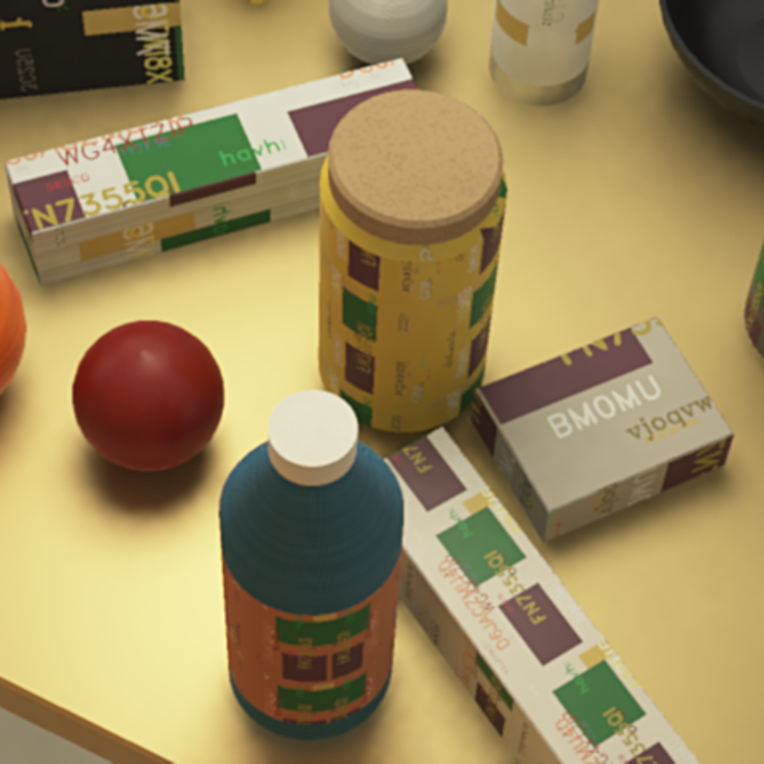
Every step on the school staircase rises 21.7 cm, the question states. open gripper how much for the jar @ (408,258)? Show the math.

Distance ≈ 89.3 cm
Edges: (318, 259), (497, 263)
Size in the image = sqrt((497 - 318)^2 + (263 - 259)^2) = 179 px
Focal length ≈ 2240 px
Physical size = distance * size in the image / focal length = 89.3 * 179 / 2240 = 7.1 cm
